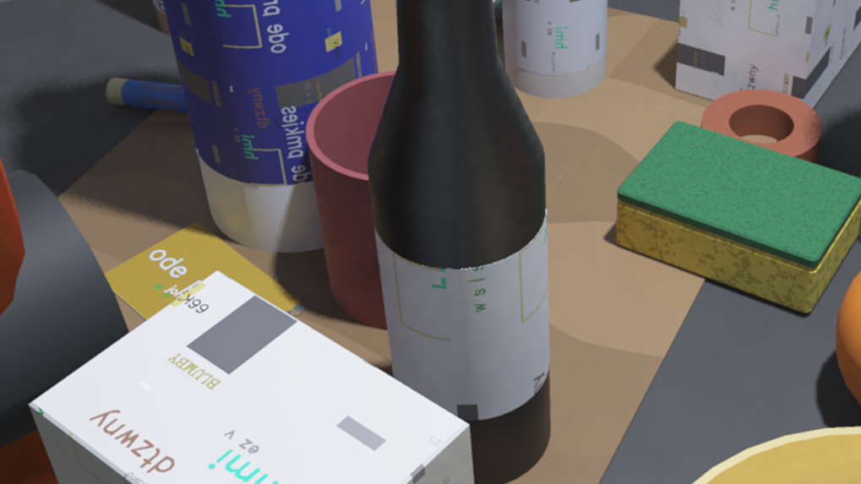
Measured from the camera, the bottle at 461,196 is 43.2cm away.
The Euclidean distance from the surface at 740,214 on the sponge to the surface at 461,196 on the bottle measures 19.7cm.
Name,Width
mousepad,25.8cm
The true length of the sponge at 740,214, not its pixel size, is 10.3cm.
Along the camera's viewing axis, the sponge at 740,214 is 59.3cm out.
